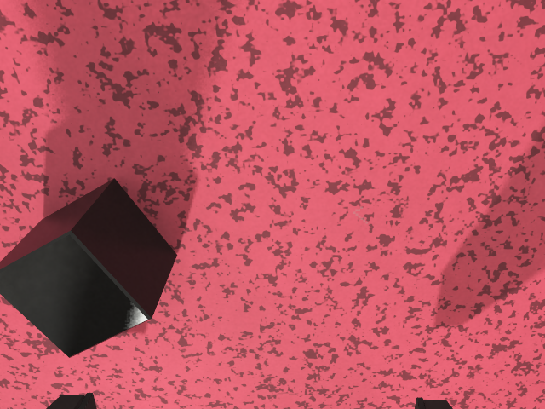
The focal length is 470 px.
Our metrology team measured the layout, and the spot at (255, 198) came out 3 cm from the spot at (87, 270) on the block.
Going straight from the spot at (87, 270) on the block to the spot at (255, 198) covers 3 cm.
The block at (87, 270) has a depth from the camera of 7 cm.
